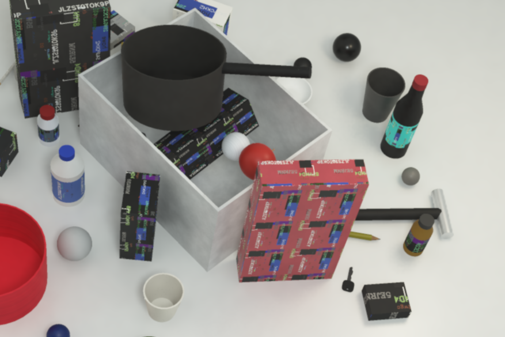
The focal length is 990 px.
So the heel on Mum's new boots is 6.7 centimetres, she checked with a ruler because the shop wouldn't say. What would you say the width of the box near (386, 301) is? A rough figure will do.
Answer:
9 centimetres
